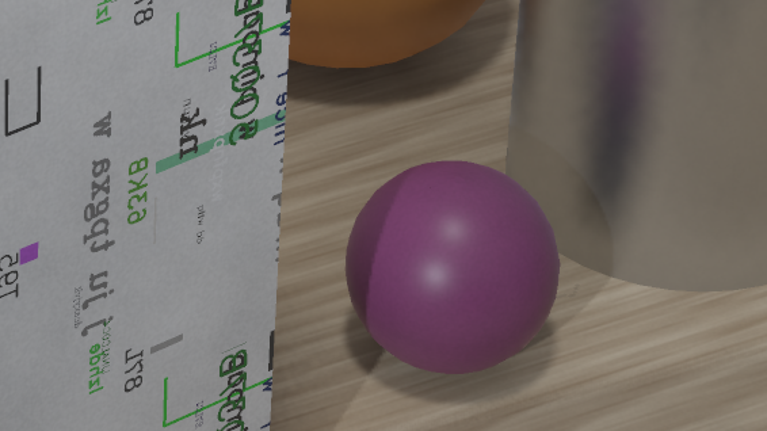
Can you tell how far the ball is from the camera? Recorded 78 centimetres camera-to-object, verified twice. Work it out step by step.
Distance from the camera ≈ 78.0 cm, as given
Answer: 78.0 cm
